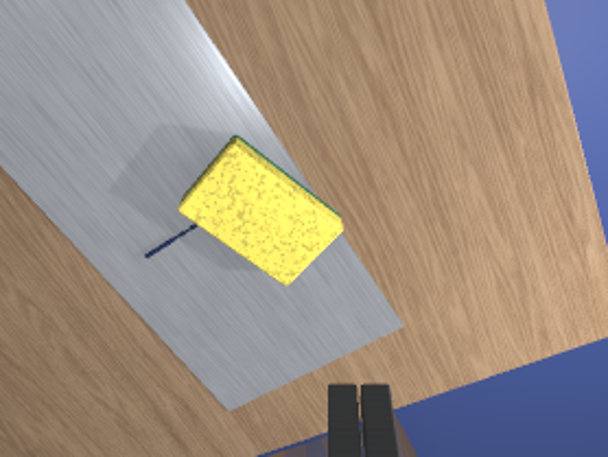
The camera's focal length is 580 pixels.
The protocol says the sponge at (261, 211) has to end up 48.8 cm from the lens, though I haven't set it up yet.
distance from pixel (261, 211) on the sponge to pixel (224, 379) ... 20.5 cm
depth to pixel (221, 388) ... 58.6 cm
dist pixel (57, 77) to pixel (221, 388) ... 32.6 cm
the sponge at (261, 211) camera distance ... 46.5 cm
